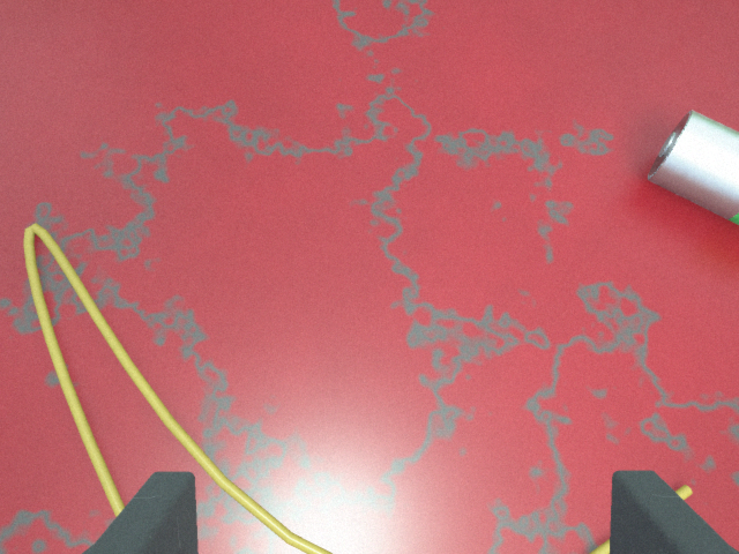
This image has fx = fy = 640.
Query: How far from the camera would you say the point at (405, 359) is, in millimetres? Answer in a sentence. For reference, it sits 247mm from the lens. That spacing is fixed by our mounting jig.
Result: The range from the camera to the point at (405, 359) is 247mm.
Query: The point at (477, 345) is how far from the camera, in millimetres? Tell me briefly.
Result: The camera is separated from the point at (477, 345) by 251mm.
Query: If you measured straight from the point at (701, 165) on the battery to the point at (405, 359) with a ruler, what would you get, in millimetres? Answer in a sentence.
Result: Measured point to point, the point at (701, 165) on the battery and the point at (405, 359) are 143mm apart.
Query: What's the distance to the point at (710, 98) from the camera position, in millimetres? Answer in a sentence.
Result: The camera sees the point at (710, 98) at a depth of 308mm.
